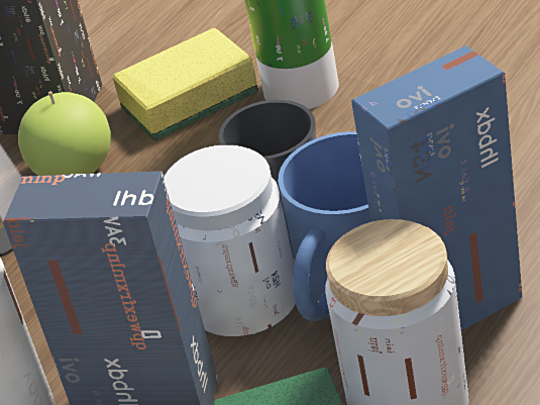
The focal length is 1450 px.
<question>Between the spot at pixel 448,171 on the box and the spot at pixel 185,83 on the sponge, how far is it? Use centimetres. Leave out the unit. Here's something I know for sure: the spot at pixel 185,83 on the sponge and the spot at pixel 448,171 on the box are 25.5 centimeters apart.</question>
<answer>25.5</answer>
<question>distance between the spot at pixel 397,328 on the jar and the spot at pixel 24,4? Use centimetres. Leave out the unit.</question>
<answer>33.3</answer>
